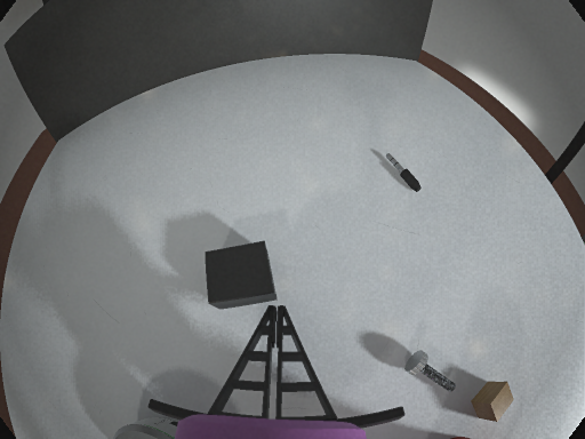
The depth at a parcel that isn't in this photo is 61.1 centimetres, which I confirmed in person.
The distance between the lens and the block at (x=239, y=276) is 13.9 centimetres.
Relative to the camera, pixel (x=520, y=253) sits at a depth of 16.5 centimetres.
